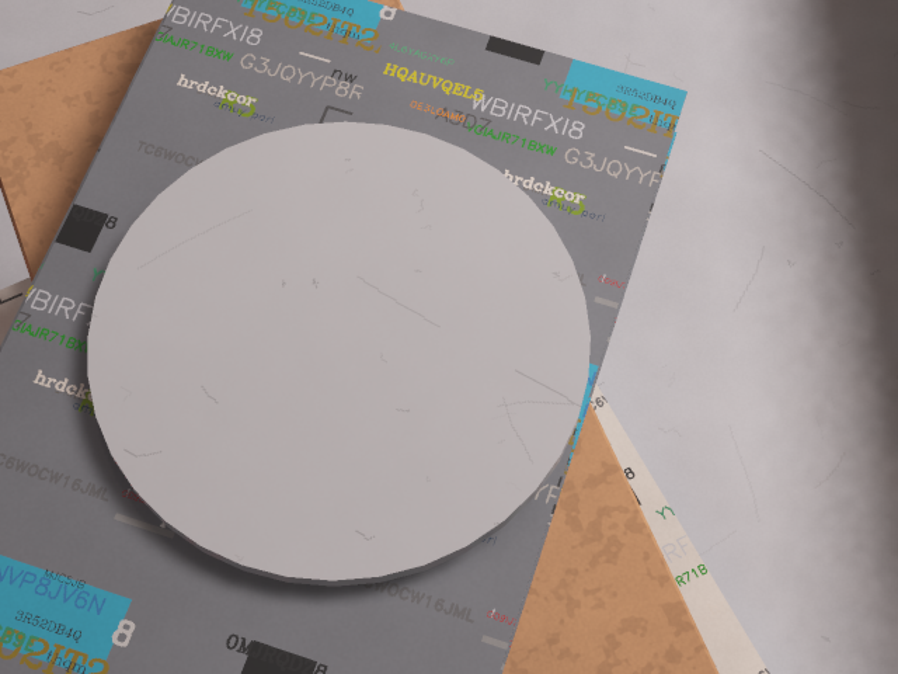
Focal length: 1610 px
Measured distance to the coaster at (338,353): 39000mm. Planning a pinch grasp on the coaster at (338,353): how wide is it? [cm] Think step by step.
39000mm can't be right, so I'll go by the picture.
Distance from the camera ≈ 32.4 cm
Endpoints: (89, 354), (588, 354)
Span in pixels = 588 - 89 = 499 px
True span = distance from the camera * span in pixels / focal length = 32.4 * 499 / 1610 = 10.0 cm
